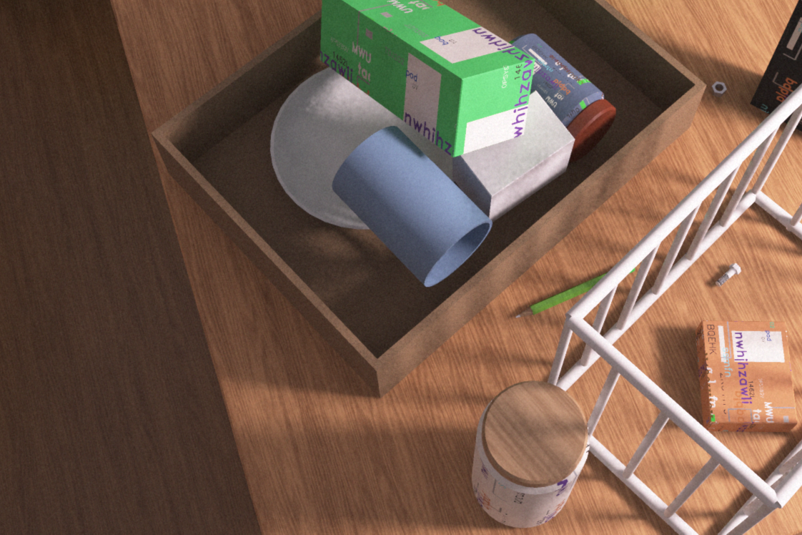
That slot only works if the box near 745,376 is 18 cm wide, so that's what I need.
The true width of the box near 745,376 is 8 cm.
